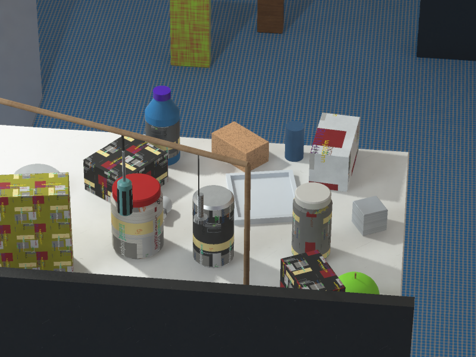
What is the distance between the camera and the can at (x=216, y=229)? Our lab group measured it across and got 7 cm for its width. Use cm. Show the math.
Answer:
True size = 7.0 cm (your figure)
Edges: (193, 226), (234, 226)
Apparent size = 234 - 193 = 41 px
Focal length ≈ 1840 px
Distance from the camera = focal length × true size / apparent size = 1840 × 7.0 / 41 = 314.1 cm
